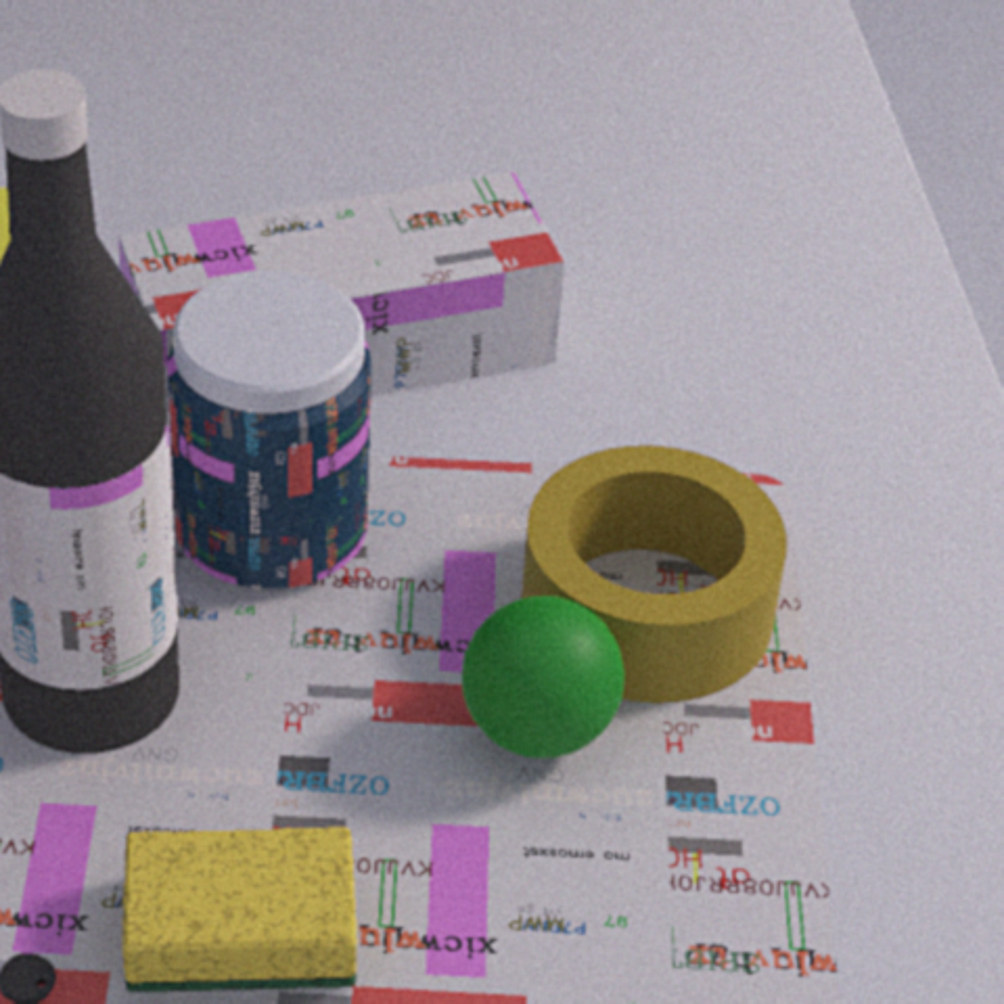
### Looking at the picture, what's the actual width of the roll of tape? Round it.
11 cm

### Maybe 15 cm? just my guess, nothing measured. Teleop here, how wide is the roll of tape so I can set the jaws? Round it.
11 cm

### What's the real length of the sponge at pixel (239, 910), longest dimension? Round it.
9 cm

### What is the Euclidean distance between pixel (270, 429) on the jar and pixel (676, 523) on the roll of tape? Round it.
20 cm

